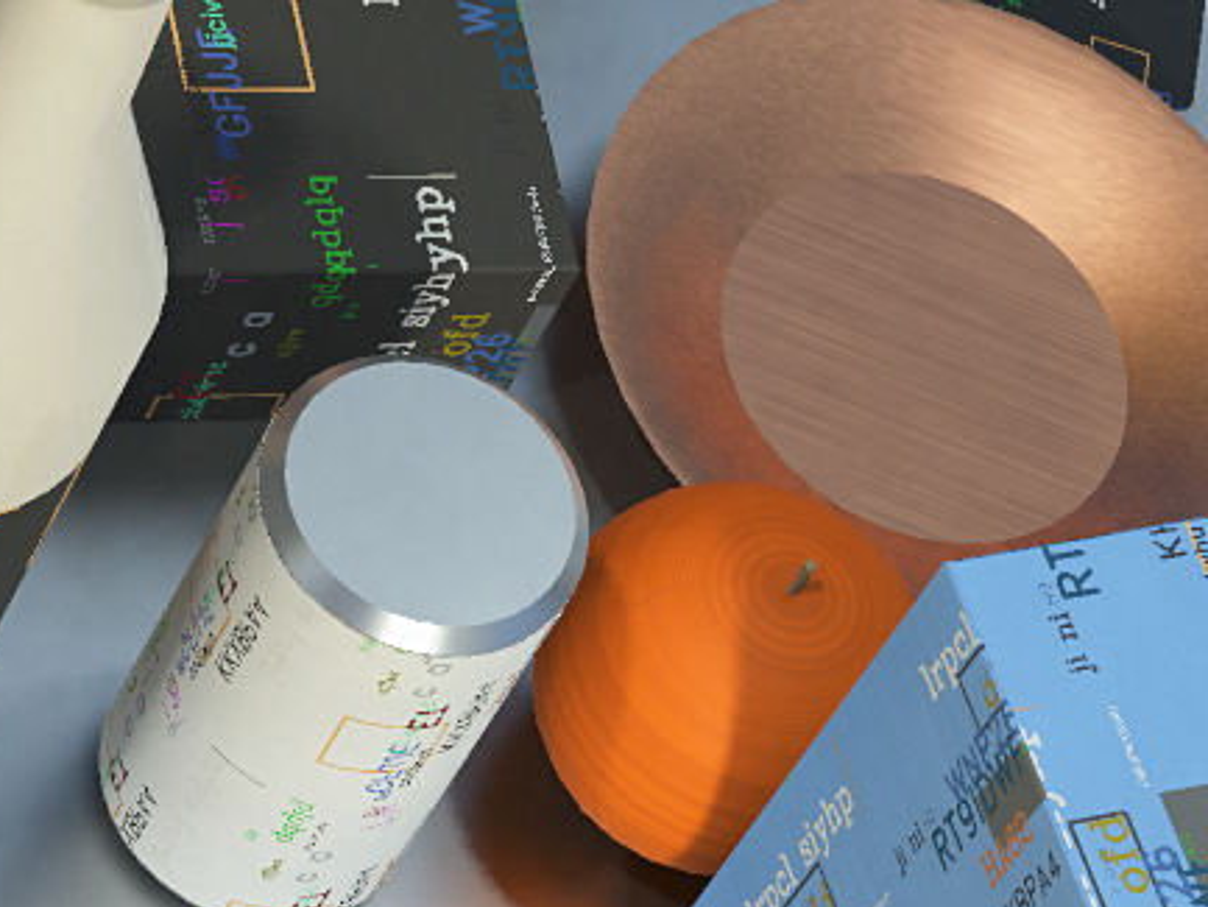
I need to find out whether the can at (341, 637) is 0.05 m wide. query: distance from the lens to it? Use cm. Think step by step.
Physical span ≈ 6.5 cm
Opposite edges: (198, 550), (480, 731)
Span in pixels = √((480 - 198)² + (731 - 550)²) = 335 px
Focal length ≈ 7800 px
Distance from the camera = focal length × physical span / span in pixels = 7800 × 6.5 / 335 = 151.3 cm
